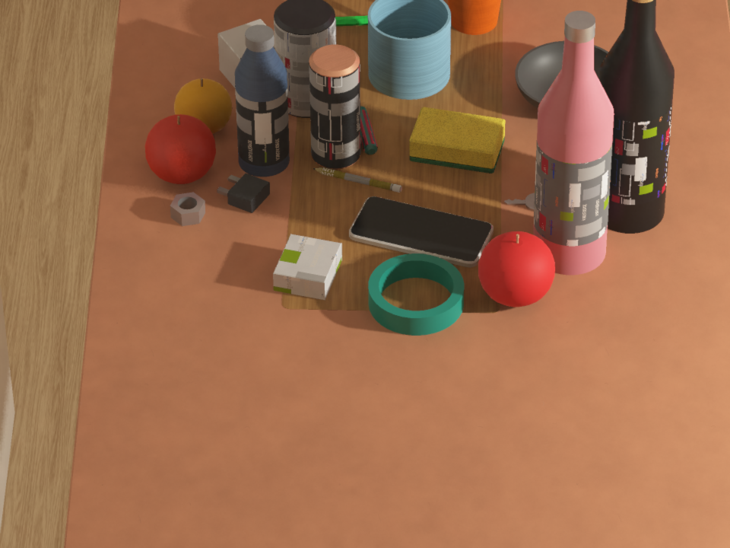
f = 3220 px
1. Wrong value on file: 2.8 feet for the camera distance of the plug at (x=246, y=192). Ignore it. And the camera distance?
approx. 11.1 feet
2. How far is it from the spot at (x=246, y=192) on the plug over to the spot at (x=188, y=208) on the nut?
approx. 0.2 feet
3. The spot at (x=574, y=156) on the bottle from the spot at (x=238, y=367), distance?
approx. 1.3 feet
